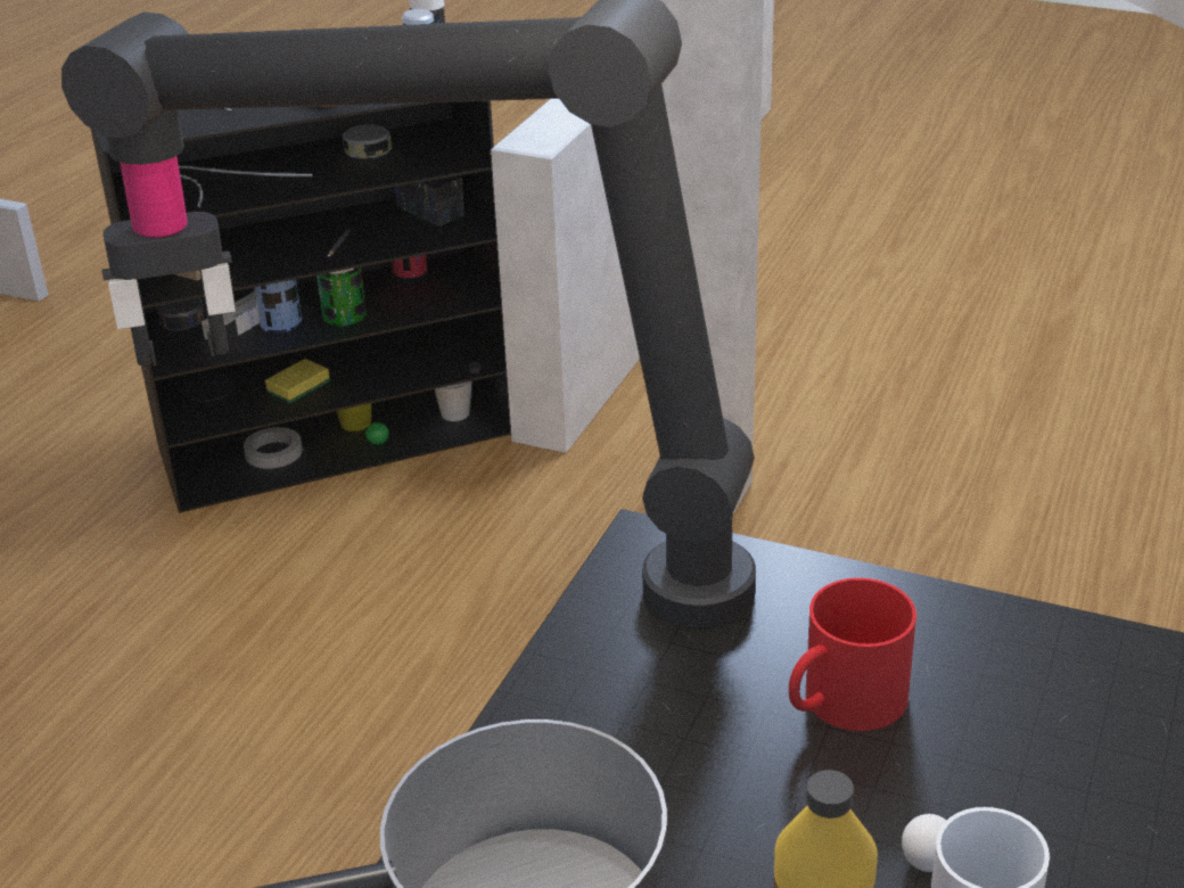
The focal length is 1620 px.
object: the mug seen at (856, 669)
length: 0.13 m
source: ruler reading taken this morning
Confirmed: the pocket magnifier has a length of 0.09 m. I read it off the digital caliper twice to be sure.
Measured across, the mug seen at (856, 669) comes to 0.09 m.
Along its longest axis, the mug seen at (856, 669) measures 0.13 m.
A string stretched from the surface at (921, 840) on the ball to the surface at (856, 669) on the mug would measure 0.17 m.
